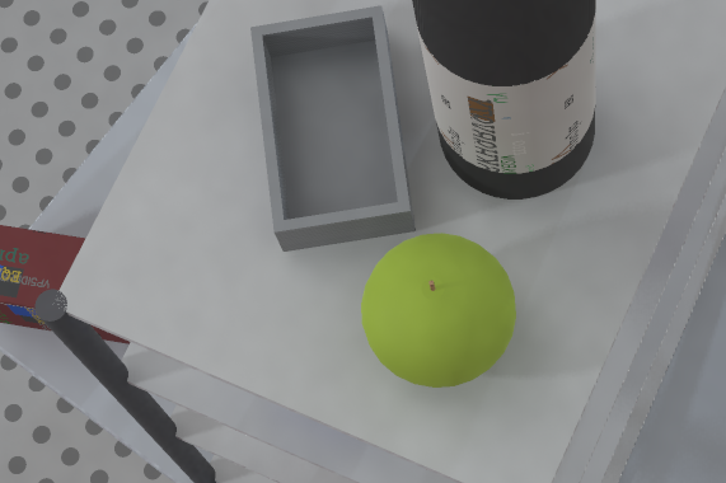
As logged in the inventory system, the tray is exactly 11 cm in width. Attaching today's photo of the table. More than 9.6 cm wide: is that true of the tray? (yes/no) yes
